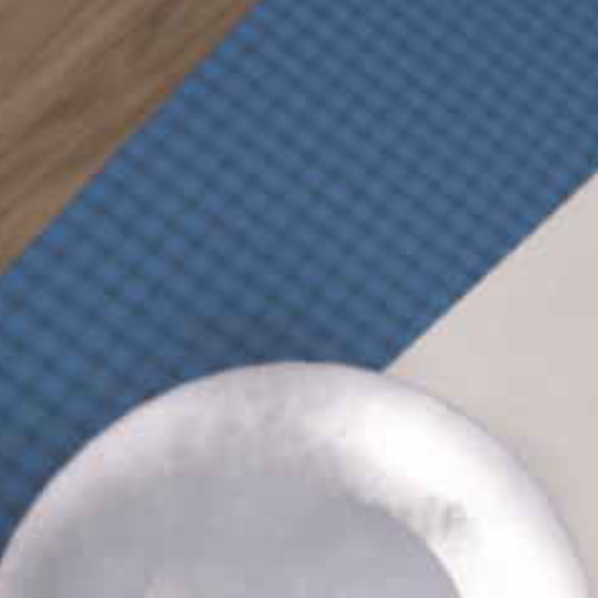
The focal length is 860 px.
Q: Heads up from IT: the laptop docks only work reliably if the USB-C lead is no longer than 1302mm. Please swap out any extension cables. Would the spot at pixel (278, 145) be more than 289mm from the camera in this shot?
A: yes
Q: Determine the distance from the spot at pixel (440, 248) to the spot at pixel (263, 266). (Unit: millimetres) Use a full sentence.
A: Measured in 3D, the distance from the spot at pixel (440, 248) to the spot at pixel (263, 266) is 84mm.
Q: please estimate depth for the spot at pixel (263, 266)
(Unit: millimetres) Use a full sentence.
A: The camera is separated from the spot at pixel (263, 266) by 396mm.
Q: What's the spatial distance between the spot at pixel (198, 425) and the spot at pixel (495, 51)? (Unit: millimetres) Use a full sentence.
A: The direct distance between the spot at pixel (198, 425) and the spot at pixel (495, 51) works out to 251mm.
